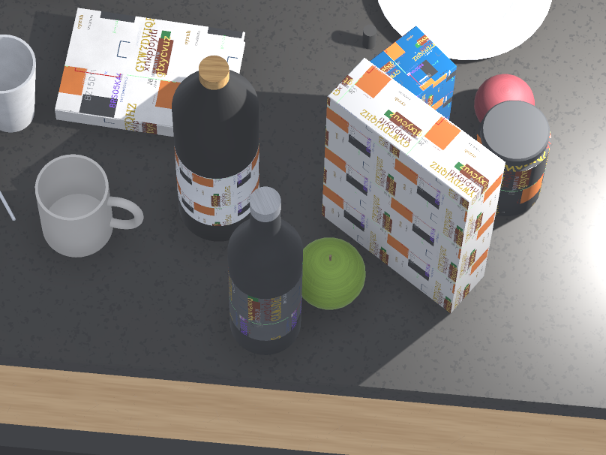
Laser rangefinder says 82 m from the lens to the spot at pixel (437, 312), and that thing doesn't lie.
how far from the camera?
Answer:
It looks closer to 2.74 m, so I'd double-check that 82 m.
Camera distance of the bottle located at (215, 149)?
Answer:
About 2.57 m
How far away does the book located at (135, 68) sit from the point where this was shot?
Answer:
About 2.84 m
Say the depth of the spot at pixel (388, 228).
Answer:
About 2.69 m
